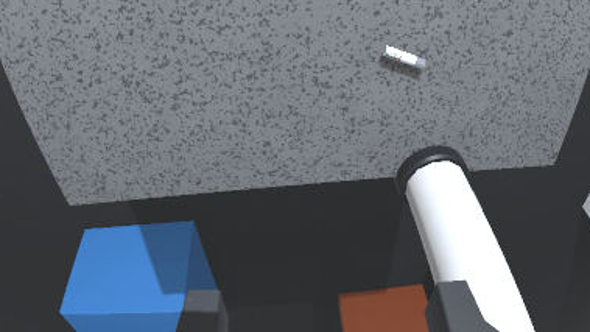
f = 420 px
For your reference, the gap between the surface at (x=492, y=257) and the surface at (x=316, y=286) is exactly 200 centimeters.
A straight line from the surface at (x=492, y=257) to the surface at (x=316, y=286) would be 200 centimeters long.
